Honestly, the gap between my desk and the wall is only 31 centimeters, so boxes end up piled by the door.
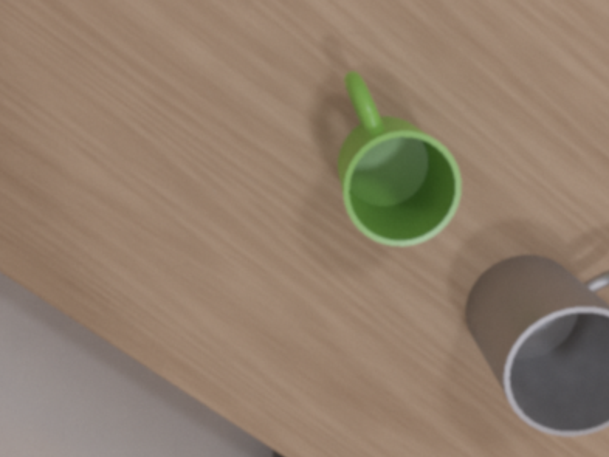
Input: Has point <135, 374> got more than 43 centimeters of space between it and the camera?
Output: Yes
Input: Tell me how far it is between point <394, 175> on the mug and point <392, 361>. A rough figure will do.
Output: 15 centimeters
